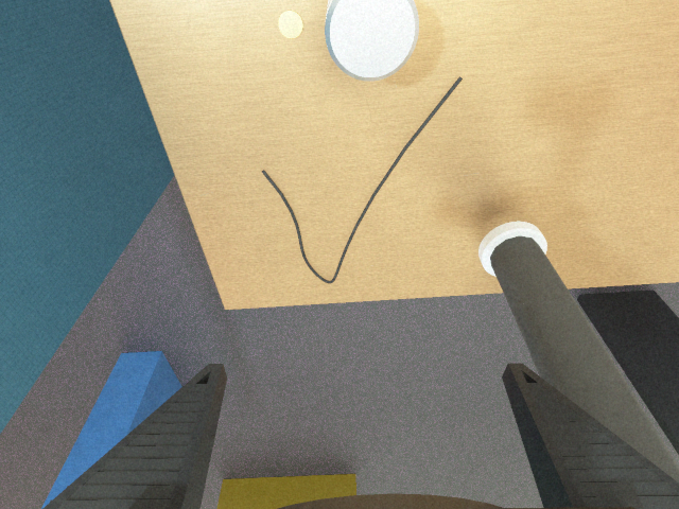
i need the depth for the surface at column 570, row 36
413 mm.

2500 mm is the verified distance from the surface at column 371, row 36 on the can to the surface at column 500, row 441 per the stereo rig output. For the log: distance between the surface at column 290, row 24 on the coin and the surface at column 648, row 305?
1665 mm.

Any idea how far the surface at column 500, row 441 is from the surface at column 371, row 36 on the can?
2500 mm.

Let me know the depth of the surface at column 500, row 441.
2295 mm.

